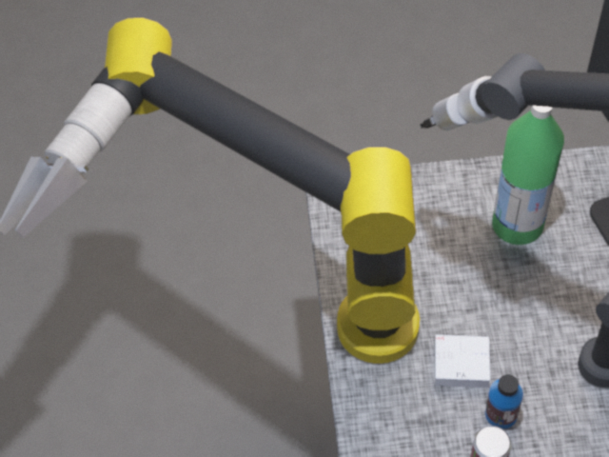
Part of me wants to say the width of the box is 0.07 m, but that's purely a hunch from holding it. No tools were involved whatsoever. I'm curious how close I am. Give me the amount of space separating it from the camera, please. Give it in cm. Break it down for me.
Actual span ≈ 8.2 cm
Edge pixels: (435, 361), (488, 361)
Span in pixels = 488 − 435 = 53 px
Focal length ≈ 1220 px
Distance from the camera = focal length × actual span ÷ span in pixels = 1220 × 8.2 ÷ 53 = 188.8 cm
